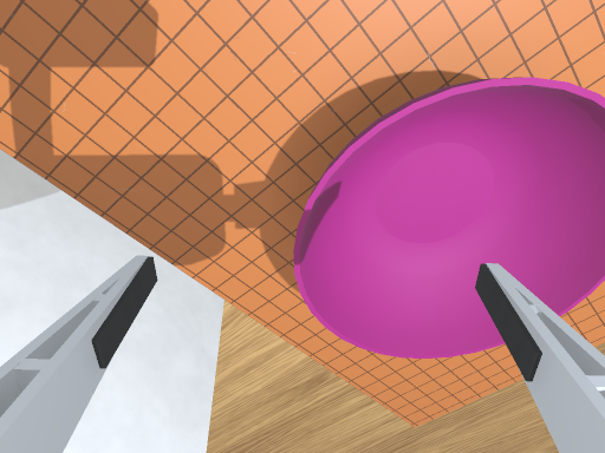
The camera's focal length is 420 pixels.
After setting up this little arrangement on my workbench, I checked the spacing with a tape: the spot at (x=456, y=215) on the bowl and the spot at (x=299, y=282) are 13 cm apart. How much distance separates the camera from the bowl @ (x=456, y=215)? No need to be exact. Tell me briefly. It's 30 cm away.
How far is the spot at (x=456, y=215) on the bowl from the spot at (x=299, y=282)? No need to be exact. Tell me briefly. It comes to 13 cm.
